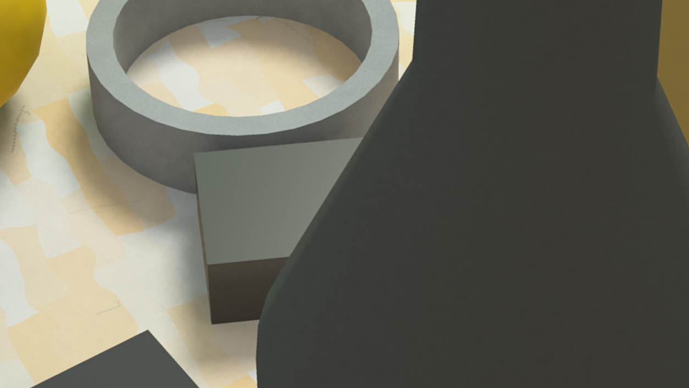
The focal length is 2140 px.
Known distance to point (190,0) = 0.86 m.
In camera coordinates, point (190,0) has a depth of 0.86 m.
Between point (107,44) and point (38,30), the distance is 0.028 m.
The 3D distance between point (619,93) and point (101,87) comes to 0.47 m.
